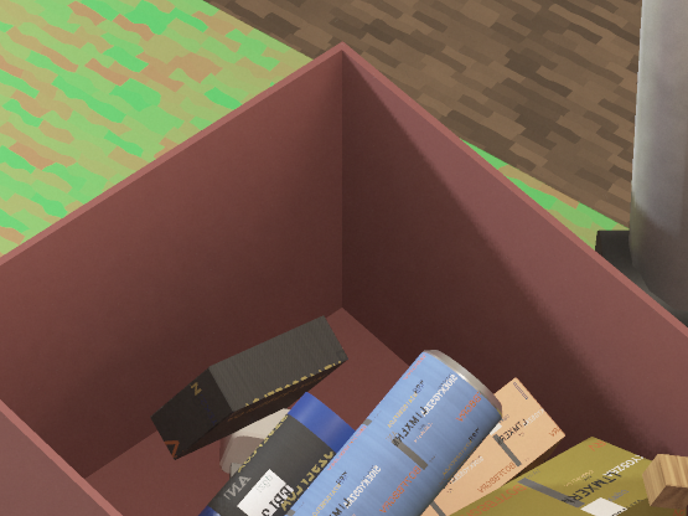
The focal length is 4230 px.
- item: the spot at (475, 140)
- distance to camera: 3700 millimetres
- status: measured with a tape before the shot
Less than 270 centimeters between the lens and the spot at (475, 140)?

nope

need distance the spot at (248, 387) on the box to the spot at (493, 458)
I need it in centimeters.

14 centimeters

